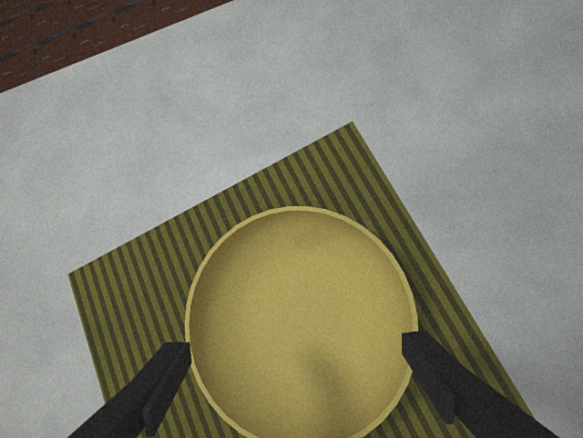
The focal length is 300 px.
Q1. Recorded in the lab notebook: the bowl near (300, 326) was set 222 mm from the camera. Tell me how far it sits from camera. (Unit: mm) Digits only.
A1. 222

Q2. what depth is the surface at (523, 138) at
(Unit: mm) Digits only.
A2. 226

